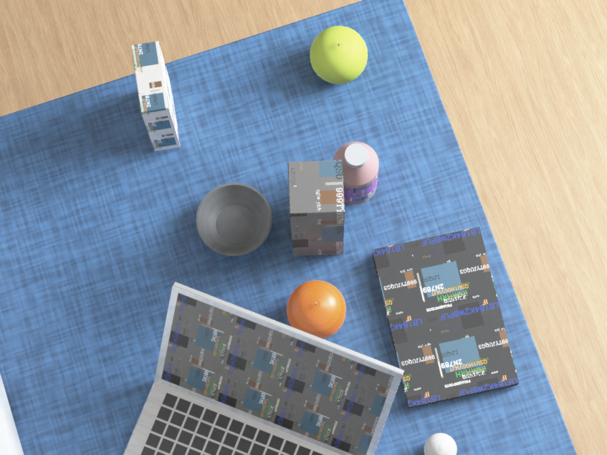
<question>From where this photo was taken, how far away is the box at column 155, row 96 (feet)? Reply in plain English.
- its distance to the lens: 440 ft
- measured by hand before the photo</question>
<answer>About 6.6 ft, going by the photo. Is 440 ft a typo?</answer>
